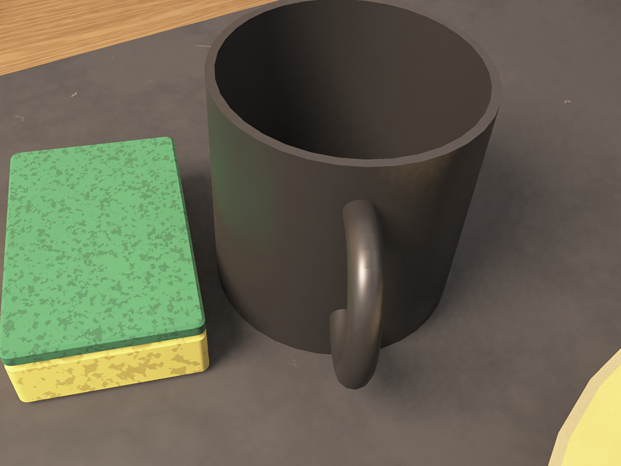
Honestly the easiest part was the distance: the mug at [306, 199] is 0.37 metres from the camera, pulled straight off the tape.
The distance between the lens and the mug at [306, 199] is 0.37 metres.
